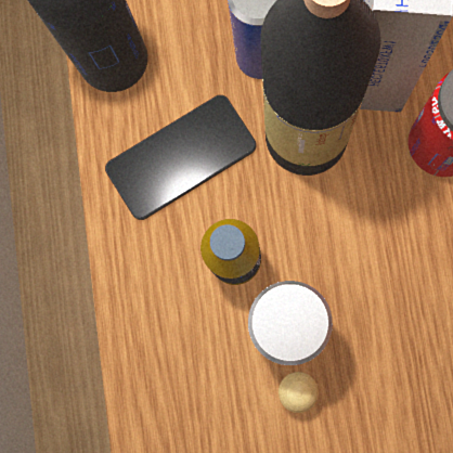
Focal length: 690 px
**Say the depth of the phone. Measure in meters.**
0.723 m

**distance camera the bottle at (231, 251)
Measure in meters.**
0.598 m

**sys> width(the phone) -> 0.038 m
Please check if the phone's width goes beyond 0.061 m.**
no

